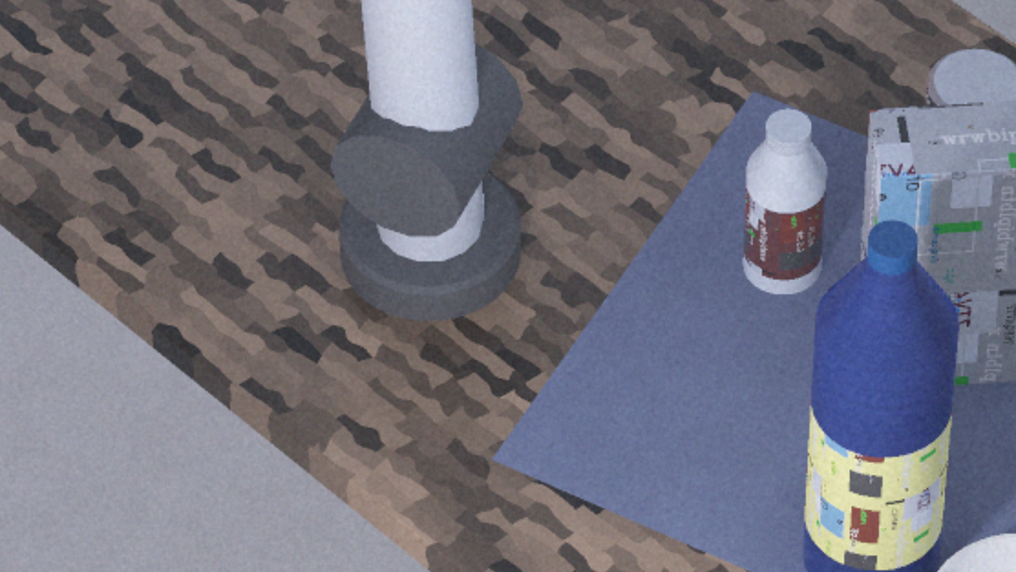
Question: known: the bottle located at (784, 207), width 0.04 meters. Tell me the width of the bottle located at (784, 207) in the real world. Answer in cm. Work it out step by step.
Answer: Actual span ≈ 4.0 cm (given)
No estimate is needed, so the answer is 4.0 cm.
